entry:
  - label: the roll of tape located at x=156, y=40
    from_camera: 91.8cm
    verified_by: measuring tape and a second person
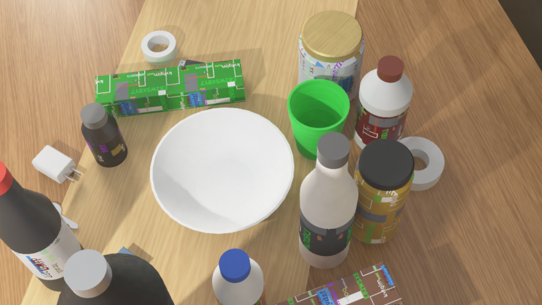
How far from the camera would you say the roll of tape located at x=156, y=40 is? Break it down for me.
Distance ≈ 91.8 cm (from the question)
Answer: 91.8 cm
